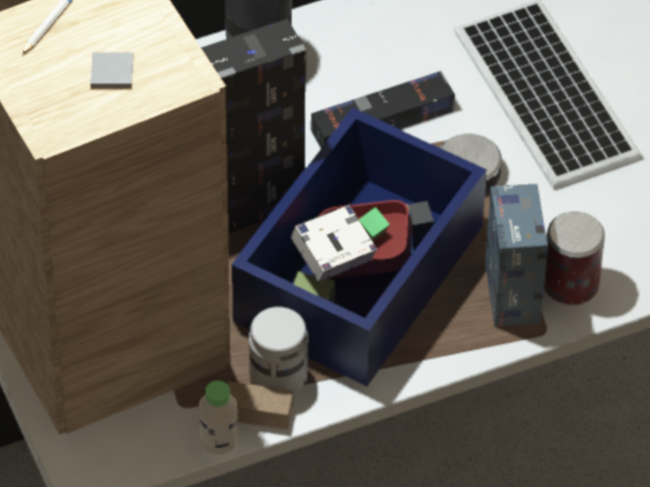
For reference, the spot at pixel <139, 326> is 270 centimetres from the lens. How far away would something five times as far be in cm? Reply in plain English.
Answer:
It works out to 1350 centimetres.
